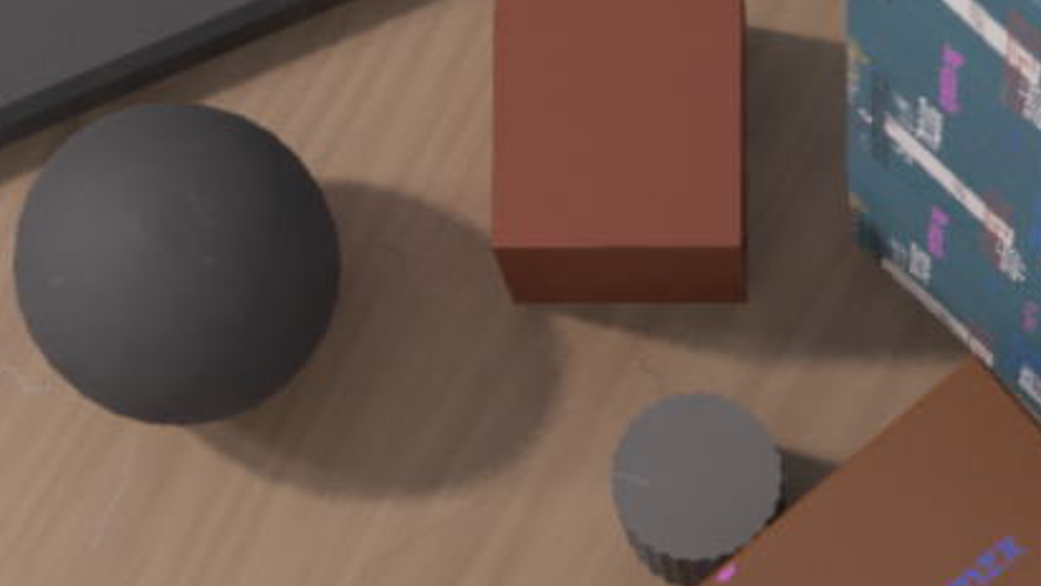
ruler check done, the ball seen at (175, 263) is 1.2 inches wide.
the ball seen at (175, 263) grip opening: 1.2 inches.
